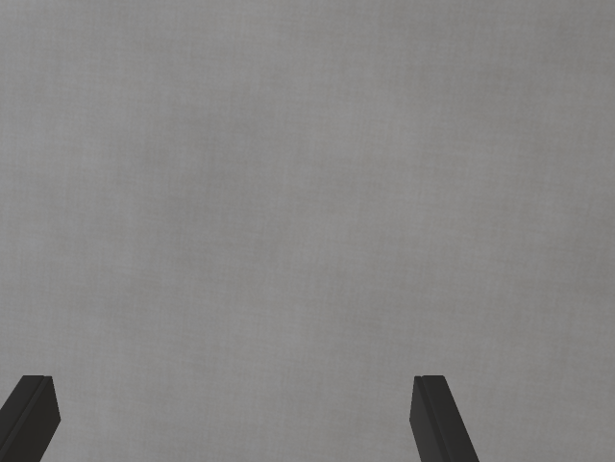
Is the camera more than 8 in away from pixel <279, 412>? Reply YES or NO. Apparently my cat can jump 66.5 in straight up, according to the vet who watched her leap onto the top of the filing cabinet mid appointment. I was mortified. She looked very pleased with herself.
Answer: NO
